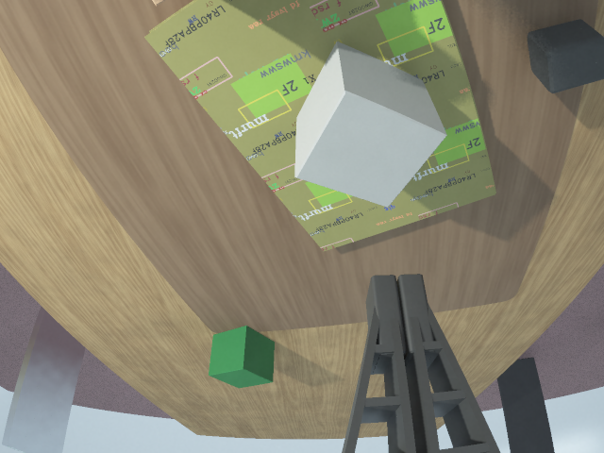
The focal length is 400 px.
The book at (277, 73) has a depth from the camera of 206 mm.
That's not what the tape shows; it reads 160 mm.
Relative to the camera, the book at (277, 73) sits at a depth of 160 mm.
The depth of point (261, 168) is 201 mm.
